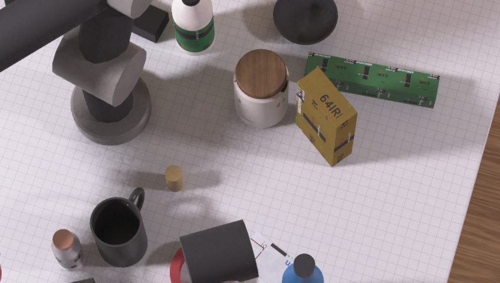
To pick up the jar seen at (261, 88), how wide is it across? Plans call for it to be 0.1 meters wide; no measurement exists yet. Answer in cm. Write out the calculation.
Depth ≈ 230.1 cm
Edge pixels: (234, 88), (288, 88)
Apparent size = 288 - 234 = 54 px
Focal length ≈ 1530 px
True size = depth × apparent size / focal length = 230.1 × 54 / 1530 = 8.1 cm
